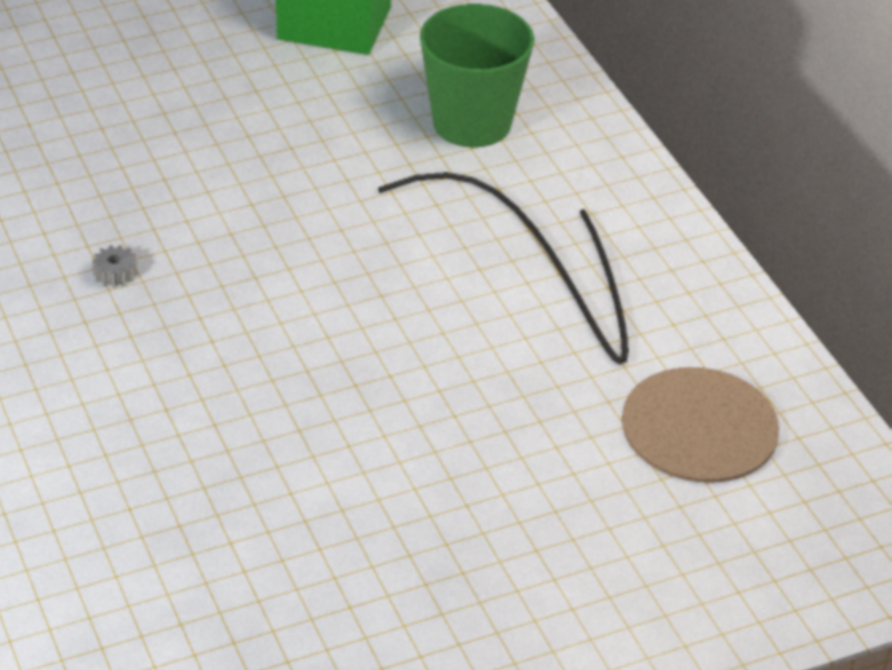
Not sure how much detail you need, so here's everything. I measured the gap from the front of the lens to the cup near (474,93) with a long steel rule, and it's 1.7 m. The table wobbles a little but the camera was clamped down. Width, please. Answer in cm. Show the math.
Distance from the camera ~ 170.0 cm (given)
Edge pixels: (426, 75), (524, 75)
Size in the image = 524 - 426 = 98 px
Focal length ~ 2360 px
True size = distance from the camera * size in the image / focal length = 170.0 * 98 / 2360 = 7.1 cm
